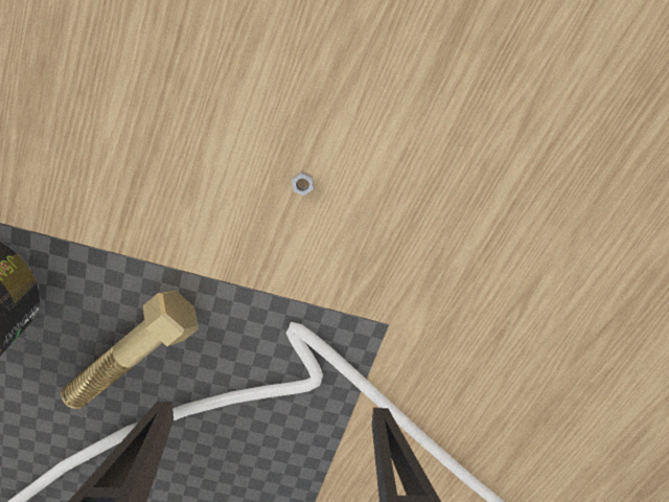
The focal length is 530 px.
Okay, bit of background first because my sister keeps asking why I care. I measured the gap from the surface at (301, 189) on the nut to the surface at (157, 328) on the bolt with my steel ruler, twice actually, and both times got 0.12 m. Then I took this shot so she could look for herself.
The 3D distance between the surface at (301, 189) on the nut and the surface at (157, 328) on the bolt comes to 0.12 m.
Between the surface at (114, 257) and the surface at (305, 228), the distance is 0.12 m.
